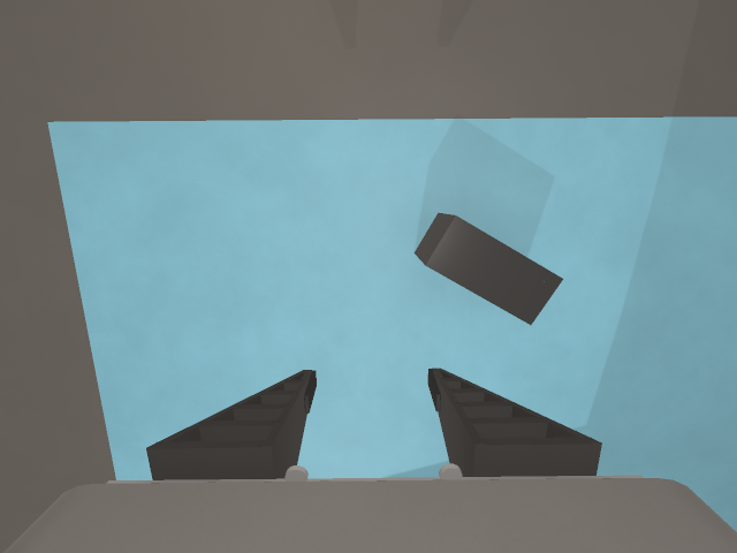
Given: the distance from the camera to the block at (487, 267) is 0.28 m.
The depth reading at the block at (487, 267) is 0.28 m.
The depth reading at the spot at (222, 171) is 0.332 m.
